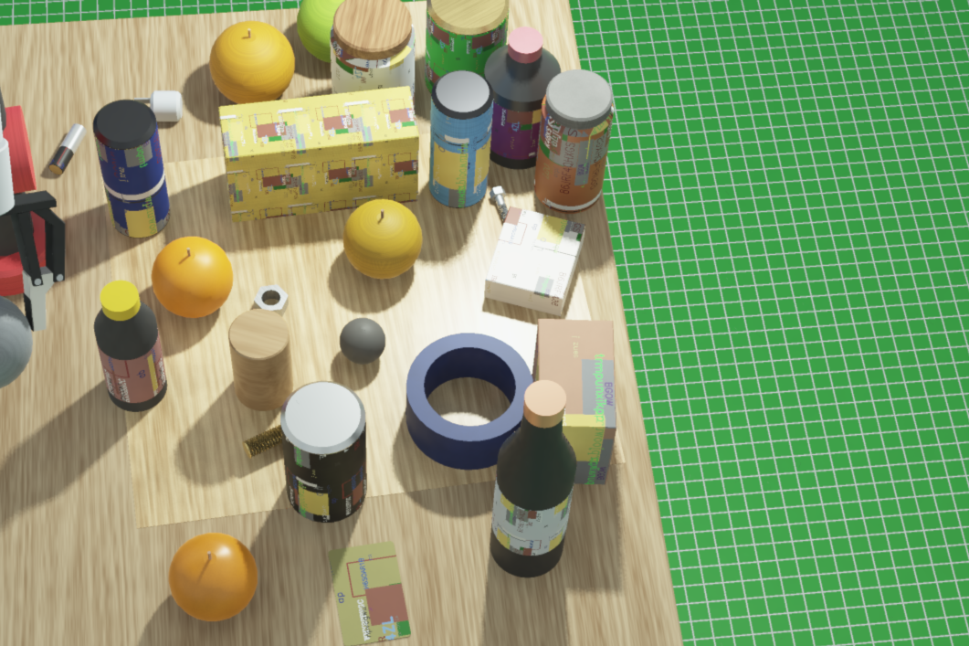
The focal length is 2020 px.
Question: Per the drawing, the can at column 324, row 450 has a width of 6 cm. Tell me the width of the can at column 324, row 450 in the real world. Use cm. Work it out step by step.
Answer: Real size ≈ 6.0 cm (from the question)
So the width is 6.0 cm.
